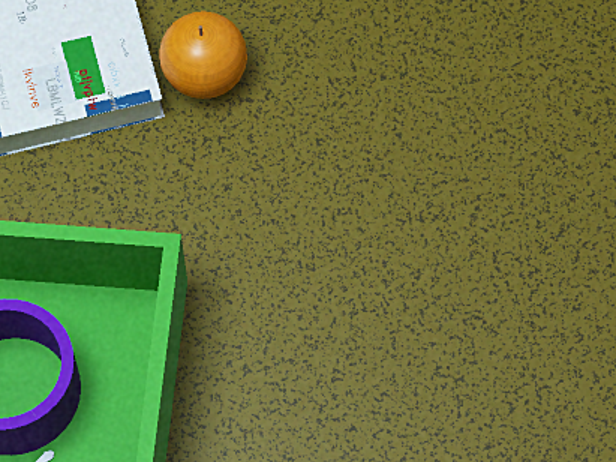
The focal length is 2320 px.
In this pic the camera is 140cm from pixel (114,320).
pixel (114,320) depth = 140cm.
